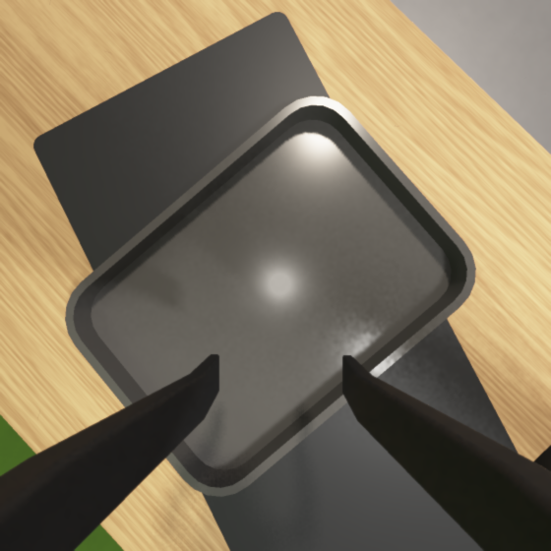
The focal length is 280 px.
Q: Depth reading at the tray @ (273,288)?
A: 9.7 inches
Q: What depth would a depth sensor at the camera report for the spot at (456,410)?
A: 9.5 inches
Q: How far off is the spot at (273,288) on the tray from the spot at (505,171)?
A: 8.9 inches
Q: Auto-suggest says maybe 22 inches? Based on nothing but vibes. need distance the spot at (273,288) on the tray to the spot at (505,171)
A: 8.9 inches
